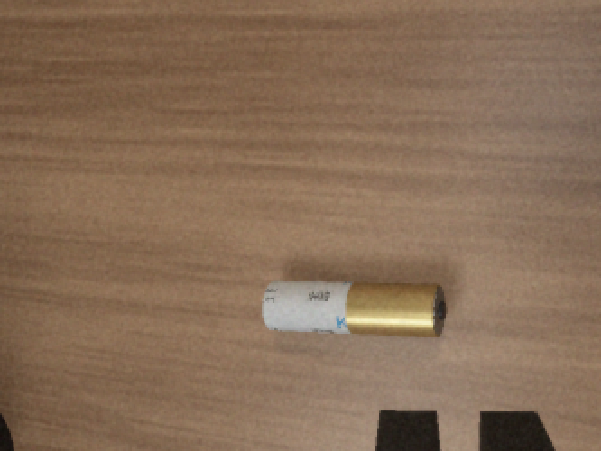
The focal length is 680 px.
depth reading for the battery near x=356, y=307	183 millimetres
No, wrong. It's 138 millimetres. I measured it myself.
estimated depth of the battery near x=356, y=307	138 millimetres
